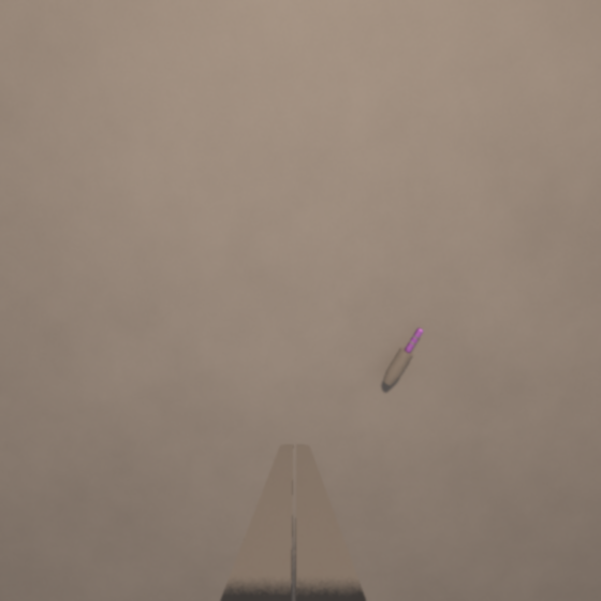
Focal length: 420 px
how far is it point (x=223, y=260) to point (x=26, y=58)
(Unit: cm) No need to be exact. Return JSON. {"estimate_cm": 12}
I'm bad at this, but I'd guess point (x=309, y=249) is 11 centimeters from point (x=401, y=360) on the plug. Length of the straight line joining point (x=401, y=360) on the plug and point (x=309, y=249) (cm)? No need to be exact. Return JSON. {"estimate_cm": 7}
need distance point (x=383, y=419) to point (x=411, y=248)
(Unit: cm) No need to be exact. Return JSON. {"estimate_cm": 10}
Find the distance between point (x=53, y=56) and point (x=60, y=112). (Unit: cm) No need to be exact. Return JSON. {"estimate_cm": 2}
